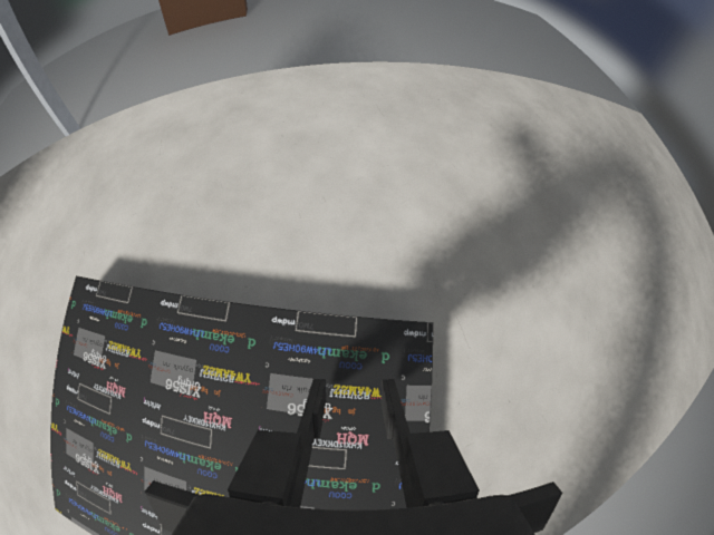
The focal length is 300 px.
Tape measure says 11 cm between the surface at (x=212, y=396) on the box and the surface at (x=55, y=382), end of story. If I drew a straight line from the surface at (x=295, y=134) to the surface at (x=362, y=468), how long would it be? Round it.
Approximately 21 cm

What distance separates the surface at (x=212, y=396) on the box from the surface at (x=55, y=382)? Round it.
11 cm

